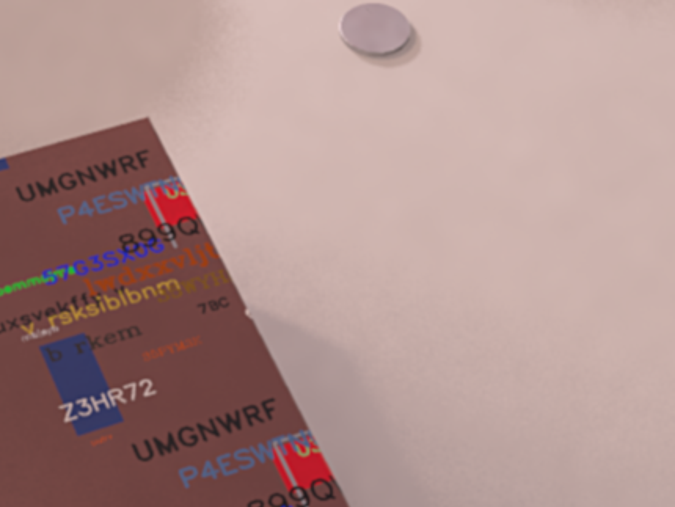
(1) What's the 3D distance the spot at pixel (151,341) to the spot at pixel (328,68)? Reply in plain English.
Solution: Around 6 inches.
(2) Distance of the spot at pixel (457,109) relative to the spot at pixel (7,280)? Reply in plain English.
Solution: Around 6.3 inches.
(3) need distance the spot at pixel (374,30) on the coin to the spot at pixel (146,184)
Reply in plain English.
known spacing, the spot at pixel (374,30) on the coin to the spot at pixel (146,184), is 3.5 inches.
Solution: It comes to 3.5 inches.
